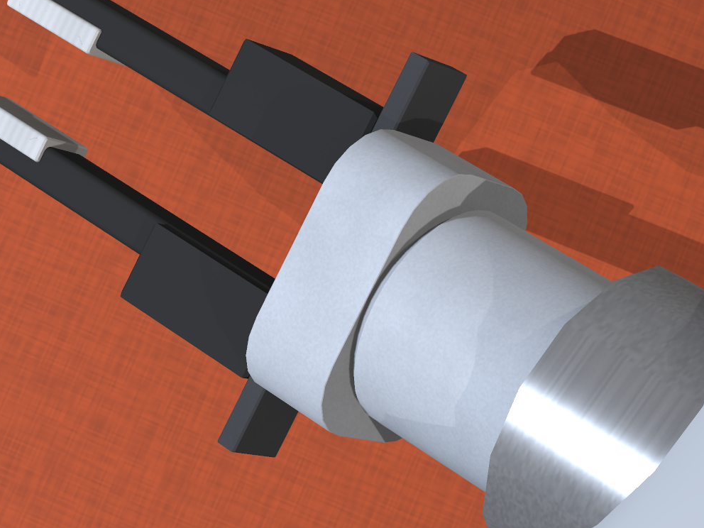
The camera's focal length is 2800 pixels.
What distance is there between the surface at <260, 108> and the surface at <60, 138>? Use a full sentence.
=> Measured point to point, the surface at <260, 108> and the surface at <60, 138> are 71 millimeters apart.
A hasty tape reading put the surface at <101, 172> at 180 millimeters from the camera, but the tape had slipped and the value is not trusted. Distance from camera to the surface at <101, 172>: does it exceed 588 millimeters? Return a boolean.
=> true
